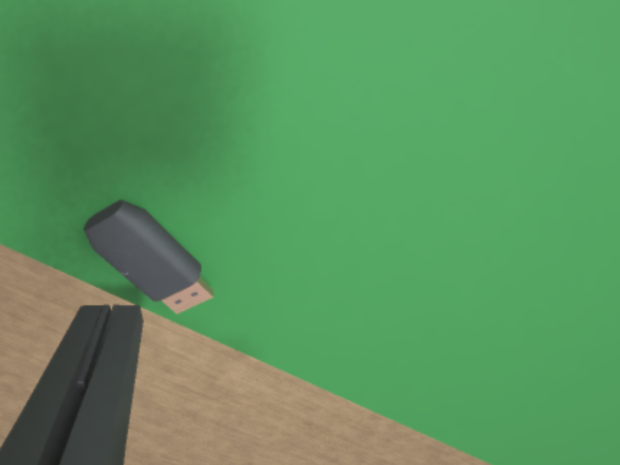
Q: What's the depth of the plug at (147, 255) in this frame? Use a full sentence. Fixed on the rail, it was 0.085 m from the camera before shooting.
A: The z-distance from the camera to the plug at (147, 255) is 0.085 m.
